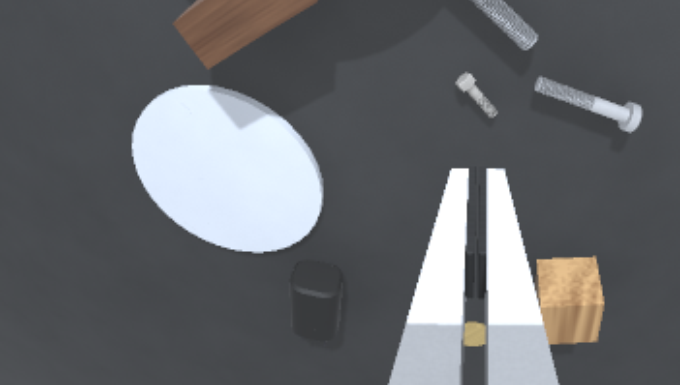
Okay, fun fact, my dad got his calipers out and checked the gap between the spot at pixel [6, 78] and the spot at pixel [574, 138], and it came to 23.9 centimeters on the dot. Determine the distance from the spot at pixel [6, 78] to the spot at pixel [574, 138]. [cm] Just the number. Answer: 23.9
